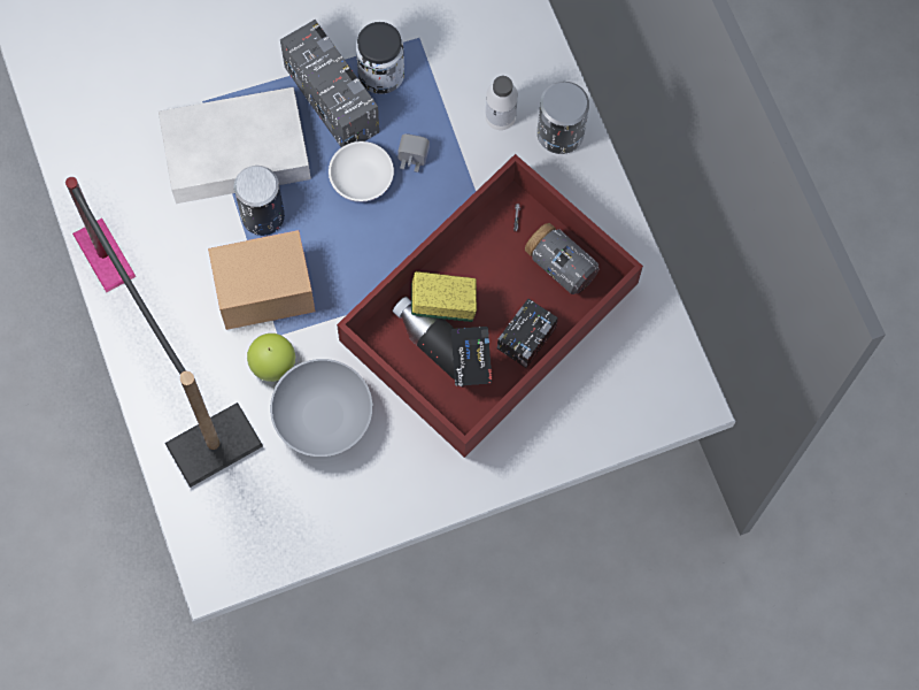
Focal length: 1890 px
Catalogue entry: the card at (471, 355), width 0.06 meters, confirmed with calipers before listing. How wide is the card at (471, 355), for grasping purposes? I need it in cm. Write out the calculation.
True size ≈ 6.0 cm (your figure)
There's nothing to calculate: the width is 6.0 cm.
